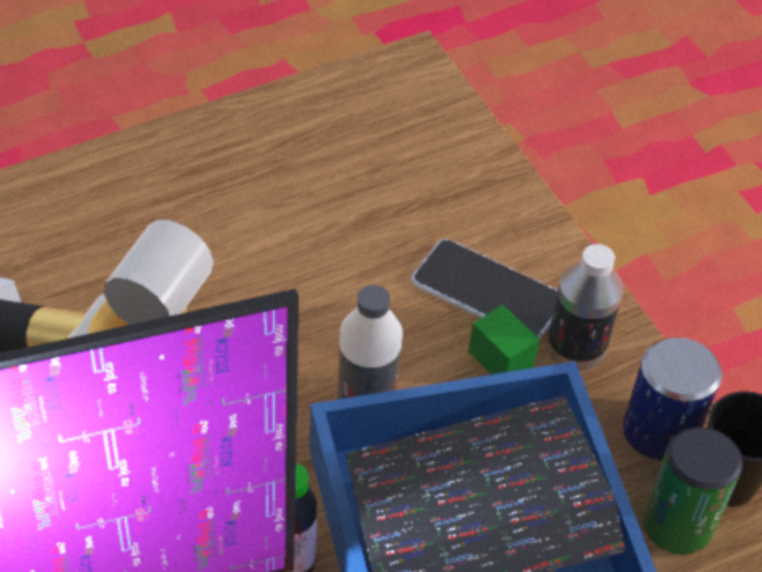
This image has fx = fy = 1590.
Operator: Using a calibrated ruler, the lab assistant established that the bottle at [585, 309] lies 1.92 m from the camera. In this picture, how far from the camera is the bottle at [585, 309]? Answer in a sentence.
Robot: The bottle at [585, 309] has a depth from the camera of 1.92 m.
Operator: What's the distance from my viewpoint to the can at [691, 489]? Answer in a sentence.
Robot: Relative to the camera, the can at [691, 489] sits at a depth of 1.75 m.
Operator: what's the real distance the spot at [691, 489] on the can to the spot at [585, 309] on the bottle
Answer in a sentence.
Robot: The Euclidean distance from the spot at [691, 489] on the can to the spot at [585, 309] on the bottle measures 0.28 m.
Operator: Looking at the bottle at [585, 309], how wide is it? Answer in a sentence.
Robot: Measured across, the bottle at [585, 309] comes to 0.07 m.
